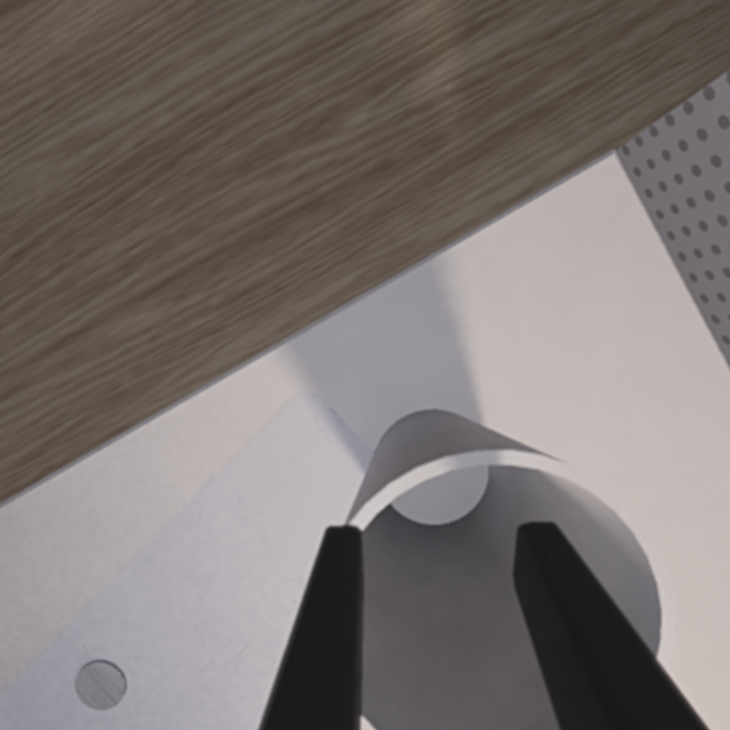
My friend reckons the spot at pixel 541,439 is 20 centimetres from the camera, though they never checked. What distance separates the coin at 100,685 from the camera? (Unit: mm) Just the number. 226
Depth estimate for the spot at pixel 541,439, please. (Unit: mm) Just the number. 214
